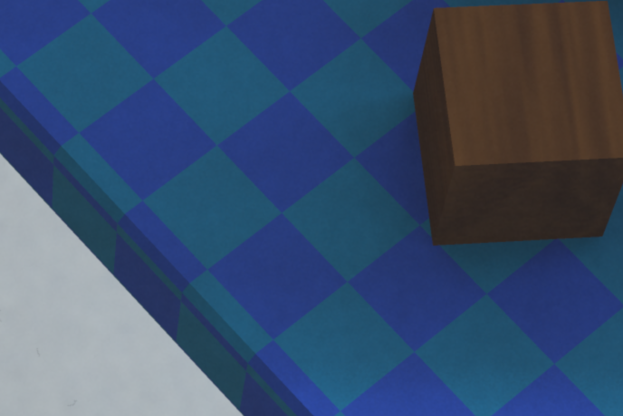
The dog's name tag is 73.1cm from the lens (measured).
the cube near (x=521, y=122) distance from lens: 64.8cm.
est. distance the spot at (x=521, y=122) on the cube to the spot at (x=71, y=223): 11cm.
